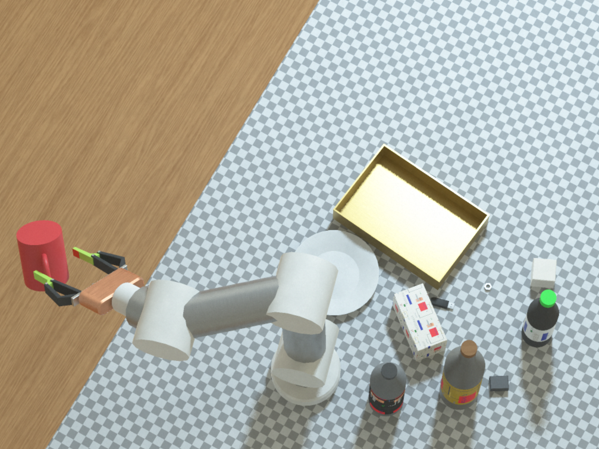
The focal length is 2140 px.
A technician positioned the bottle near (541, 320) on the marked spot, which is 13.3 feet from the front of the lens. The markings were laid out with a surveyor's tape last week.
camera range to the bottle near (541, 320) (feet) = 13.3
